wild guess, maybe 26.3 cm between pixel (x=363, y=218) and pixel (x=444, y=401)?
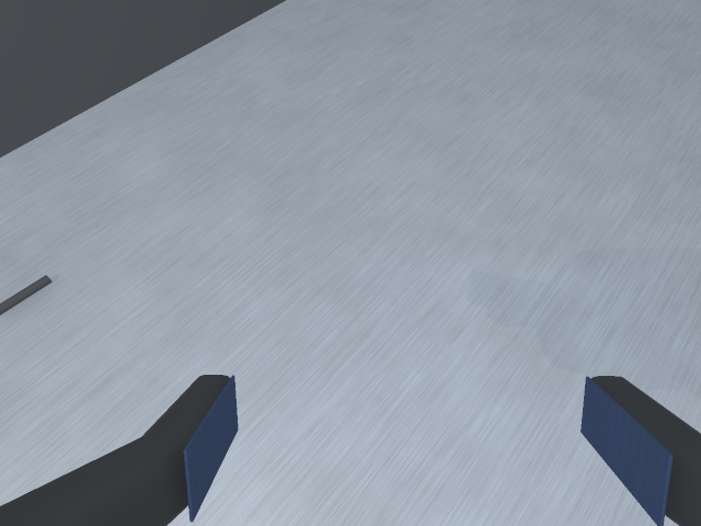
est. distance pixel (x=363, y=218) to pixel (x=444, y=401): 14.7 cm.
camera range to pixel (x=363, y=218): 34.7 cm.
